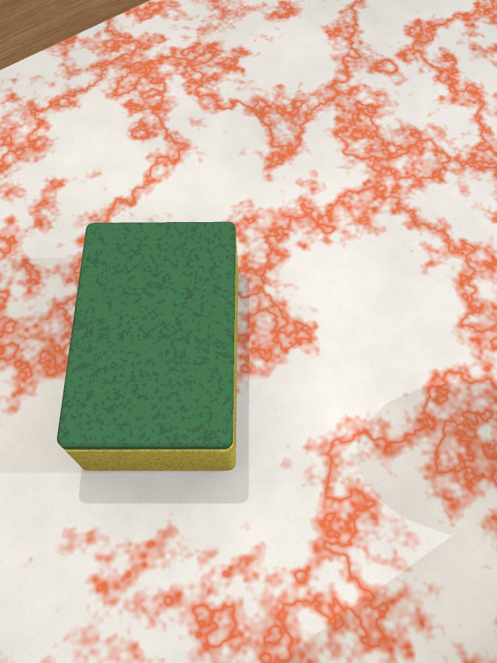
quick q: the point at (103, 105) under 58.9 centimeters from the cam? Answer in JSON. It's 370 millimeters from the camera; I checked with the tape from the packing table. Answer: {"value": true}
